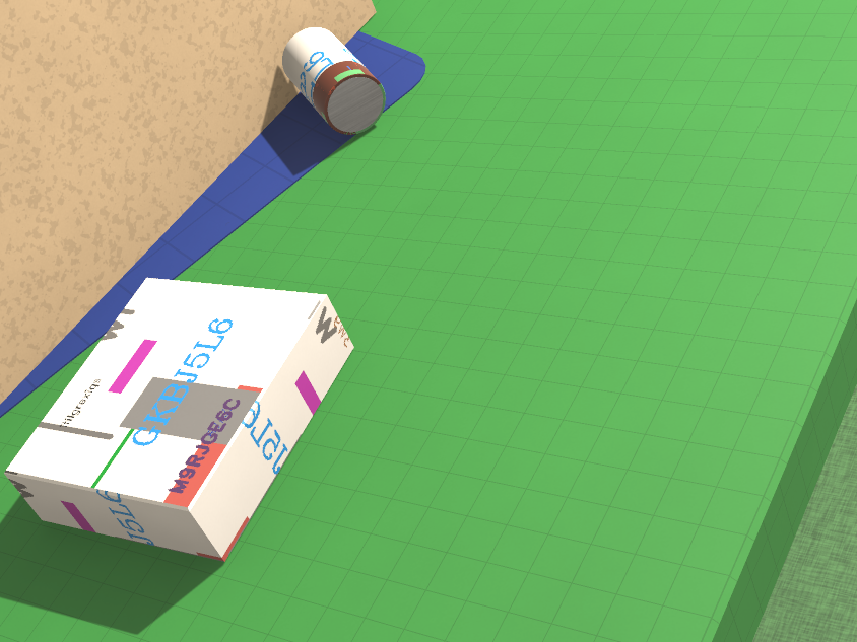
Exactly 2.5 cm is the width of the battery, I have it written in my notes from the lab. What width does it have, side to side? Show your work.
True span: about 2.5 cm (given)
So the width is 2.5 cm.
